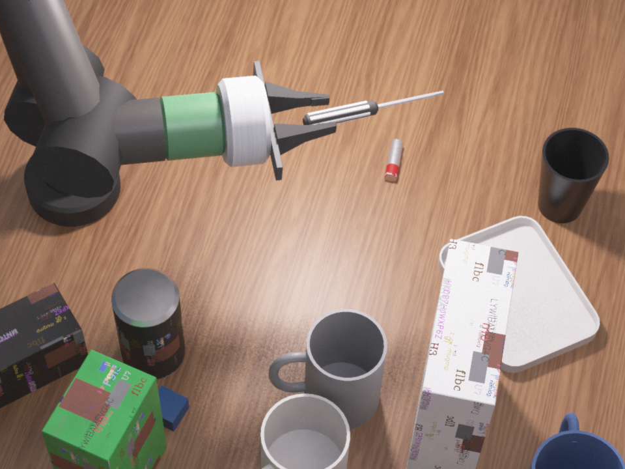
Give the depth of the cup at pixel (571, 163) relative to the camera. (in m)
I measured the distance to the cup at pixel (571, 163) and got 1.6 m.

1.6 m

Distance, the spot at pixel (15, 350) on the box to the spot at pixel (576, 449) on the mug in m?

0.56 m

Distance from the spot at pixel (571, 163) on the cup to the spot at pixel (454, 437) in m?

0.43 m

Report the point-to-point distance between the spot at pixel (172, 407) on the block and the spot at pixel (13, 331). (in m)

0.18 m

